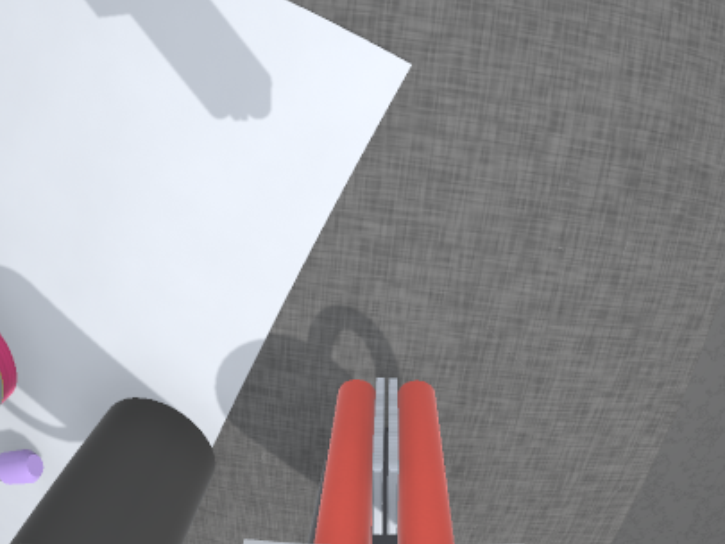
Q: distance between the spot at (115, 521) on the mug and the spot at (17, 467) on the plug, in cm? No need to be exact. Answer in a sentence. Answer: A string stretched from the spot at (115, 521) on the mug to the spot at (17, 467) on the plug would measure 15cm.
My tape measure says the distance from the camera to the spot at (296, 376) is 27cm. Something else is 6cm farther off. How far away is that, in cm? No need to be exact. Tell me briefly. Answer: Going by the figure you gave, it's 33cm.
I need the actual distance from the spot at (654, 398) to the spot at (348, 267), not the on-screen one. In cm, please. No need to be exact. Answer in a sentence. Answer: Measured point to point, the spot at (654, 398) and the spot at (348, 267) are 18cm apart.
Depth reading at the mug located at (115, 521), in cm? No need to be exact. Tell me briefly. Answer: The depth of the mug located at (115, 521) is 21cm.
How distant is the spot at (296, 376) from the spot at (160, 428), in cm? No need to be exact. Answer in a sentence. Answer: The straight-line distance between the spot at (160, 428) and the spot at (296, 376) is 8cm.
